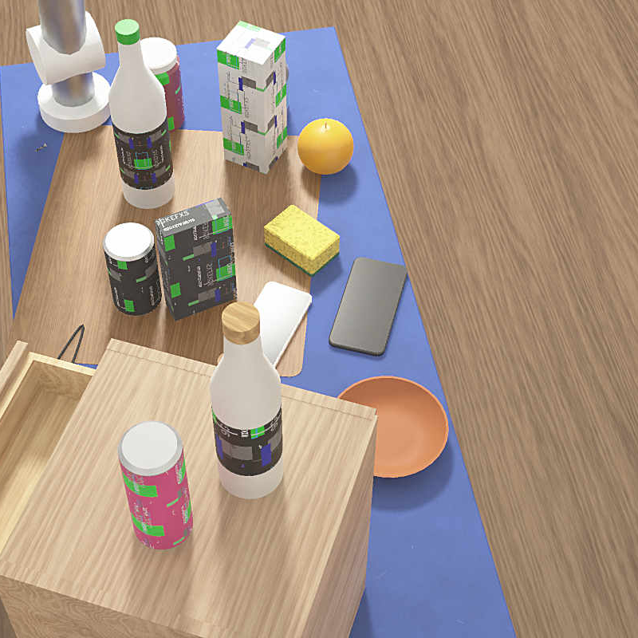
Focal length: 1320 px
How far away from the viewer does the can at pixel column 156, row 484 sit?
~1073 mm
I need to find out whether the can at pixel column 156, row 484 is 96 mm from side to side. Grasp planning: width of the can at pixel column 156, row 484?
~51 mm
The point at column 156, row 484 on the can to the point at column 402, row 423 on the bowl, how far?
~644 mm
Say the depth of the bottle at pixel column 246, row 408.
~1084 mm
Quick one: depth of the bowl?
~1669 mm
